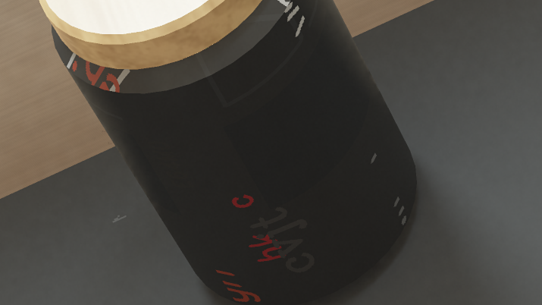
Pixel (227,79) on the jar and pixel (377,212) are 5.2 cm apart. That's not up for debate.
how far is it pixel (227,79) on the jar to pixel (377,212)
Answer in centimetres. 5.2 centimeters
